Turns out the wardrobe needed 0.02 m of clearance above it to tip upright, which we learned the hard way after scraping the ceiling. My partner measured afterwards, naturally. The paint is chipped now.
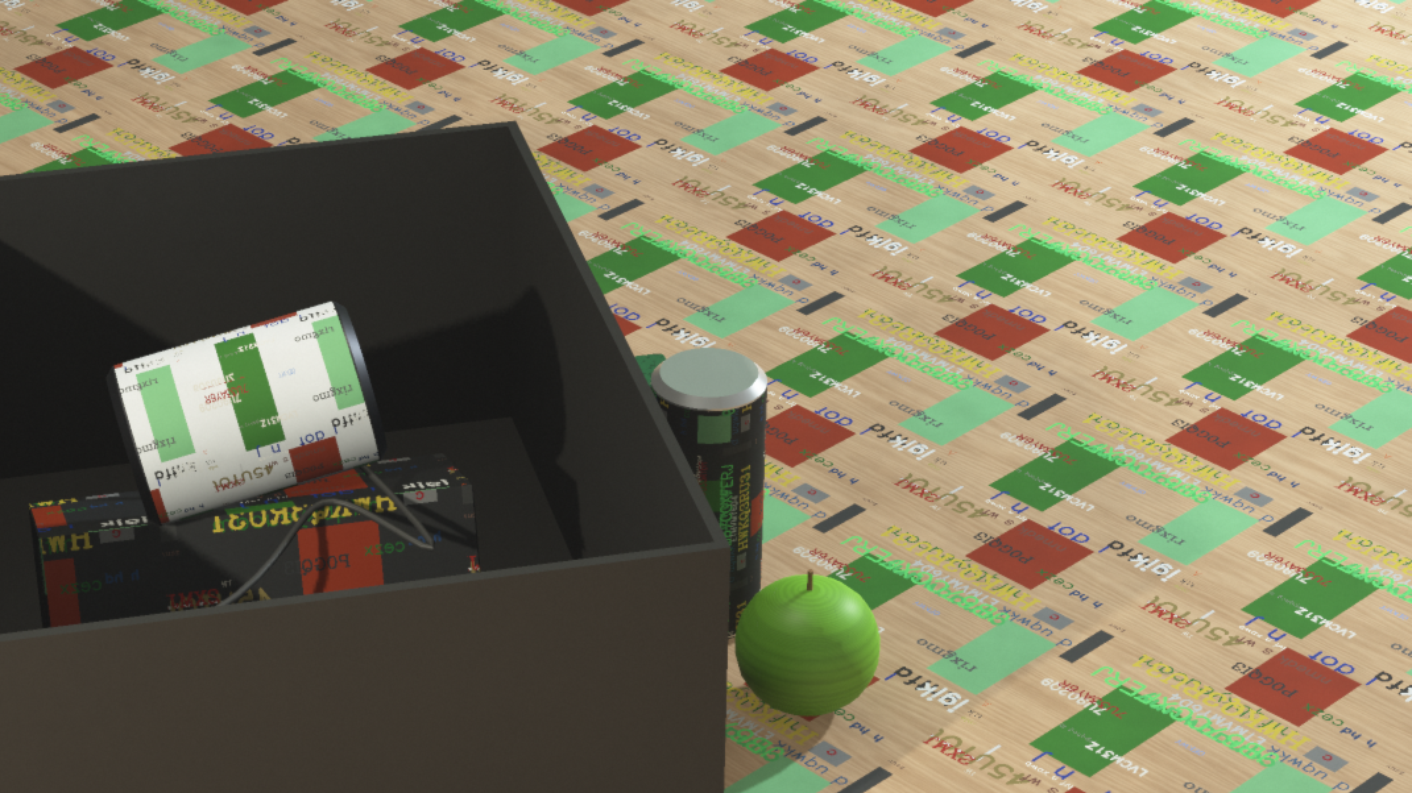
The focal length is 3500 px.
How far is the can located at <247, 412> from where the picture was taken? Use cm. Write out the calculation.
Actual size ≈ 10.9 cm
Edges: (125, 449), (368, 377)
Size in the image = √((368 − 125)² + (449 − 377)²) = 253 px
Distance from the camera = focal length × actual size / size in the image = 3500 × 10.9 / 253 = 150.8 cm
